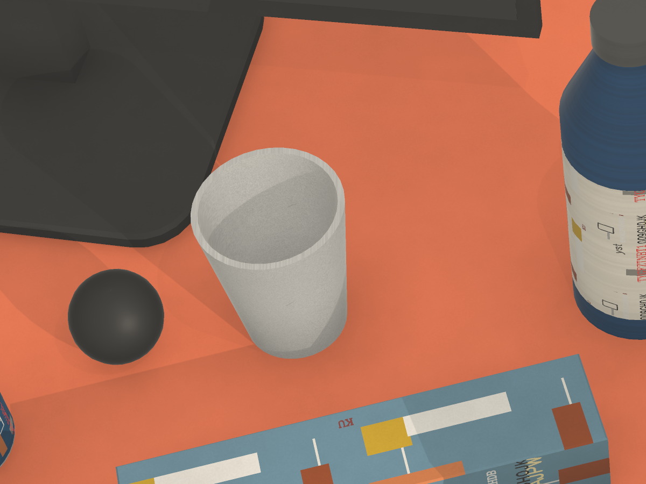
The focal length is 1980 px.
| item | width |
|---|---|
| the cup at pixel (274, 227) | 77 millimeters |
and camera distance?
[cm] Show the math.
True size ≈ 7.7 cm, as given
Edges: (205, 254), (346, 251)
Size in pixels = √((346 - 205)² + (254 - 251)²) = 141 px
Distance from the camera = focal length · true size / size in pixels = 1980 · 7.7 / 141 = 108.1 cm
